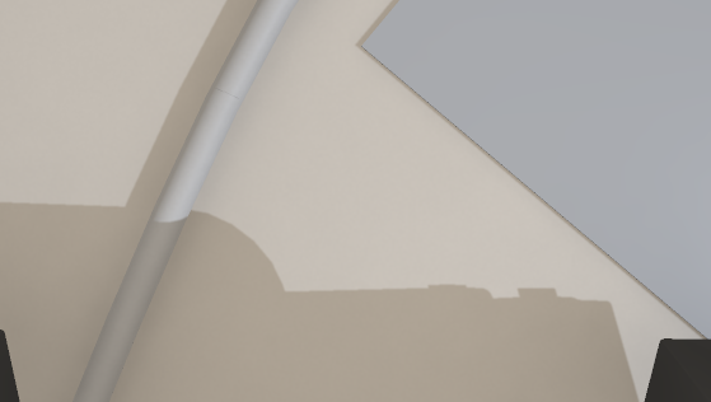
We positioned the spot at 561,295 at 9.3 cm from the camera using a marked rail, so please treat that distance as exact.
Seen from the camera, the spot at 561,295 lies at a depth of 9.3 cm.
